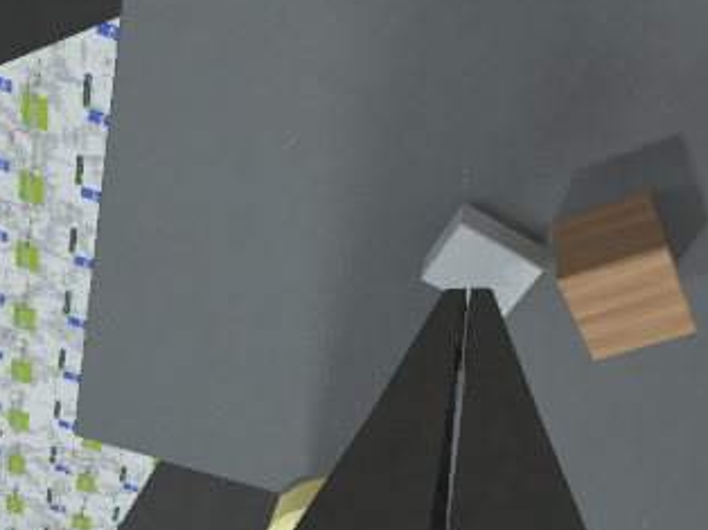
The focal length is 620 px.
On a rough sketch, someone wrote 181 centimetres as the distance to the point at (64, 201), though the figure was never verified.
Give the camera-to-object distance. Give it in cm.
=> 135 centimetres
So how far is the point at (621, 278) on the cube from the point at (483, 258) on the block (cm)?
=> 6 centimetres
